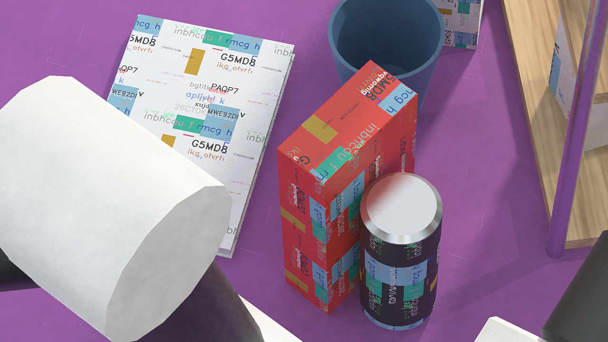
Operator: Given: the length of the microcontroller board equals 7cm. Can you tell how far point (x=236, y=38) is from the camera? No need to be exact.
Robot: 144cm.
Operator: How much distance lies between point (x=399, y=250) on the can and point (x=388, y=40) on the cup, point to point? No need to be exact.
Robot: 24cm.
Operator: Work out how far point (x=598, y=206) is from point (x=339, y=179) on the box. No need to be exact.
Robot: 25cm.
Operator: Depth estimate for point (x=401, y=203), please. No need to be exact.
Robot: 122cm.
